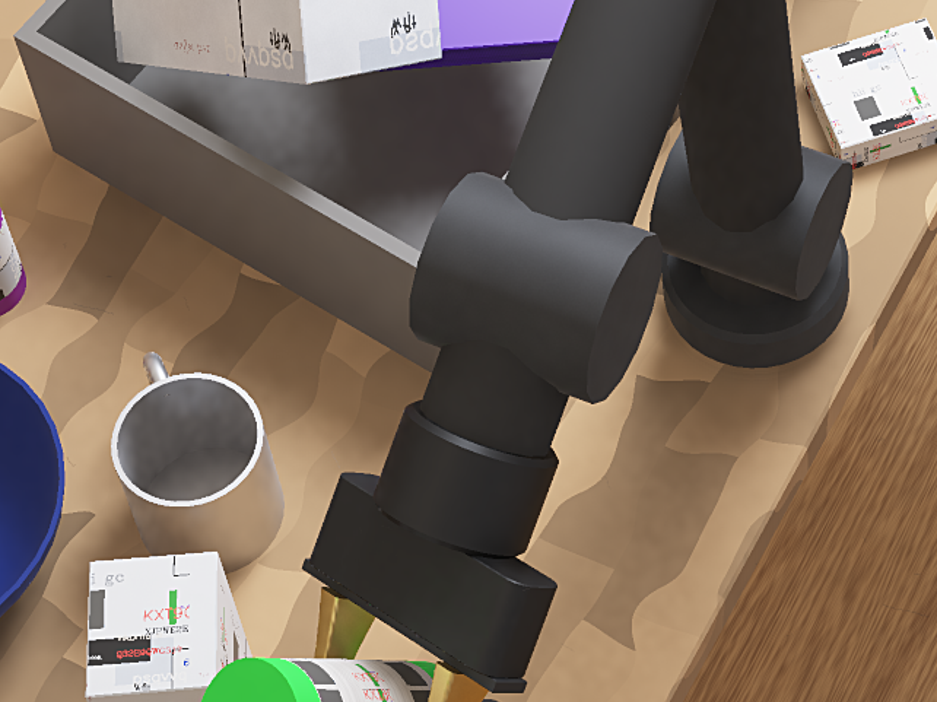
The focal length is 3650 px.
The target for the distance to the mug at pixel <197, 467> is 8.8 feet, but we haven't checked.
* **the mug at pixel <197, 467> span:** 0.4 feet.
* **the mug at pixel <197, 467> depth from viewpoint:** 6.7 feet.
